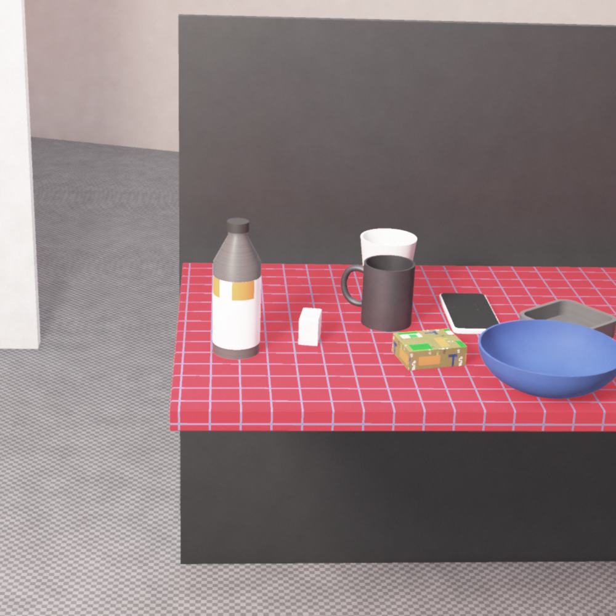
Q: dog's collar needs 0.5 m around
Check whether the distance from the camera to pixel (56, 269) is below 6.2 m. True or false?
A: true
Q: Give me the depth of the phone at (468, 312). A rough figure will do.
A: approximately 1.9 m
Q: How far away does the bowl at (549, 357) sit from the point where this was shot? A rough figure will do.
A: approximately 1.7 m
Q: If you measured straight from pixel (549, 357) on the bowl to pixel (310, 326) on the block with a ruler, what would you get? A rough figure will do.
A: approximately 0.3 m
